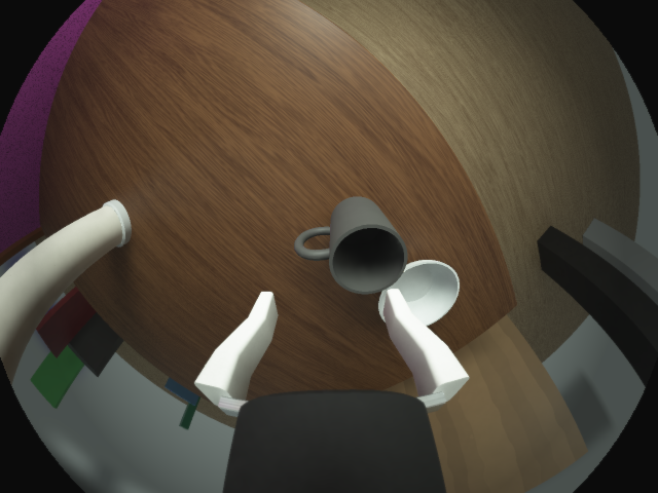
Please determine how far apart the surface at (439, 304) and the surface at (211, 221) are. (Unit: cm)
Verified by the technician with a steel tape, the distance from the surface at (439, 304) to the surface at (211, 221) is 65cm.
65cm.

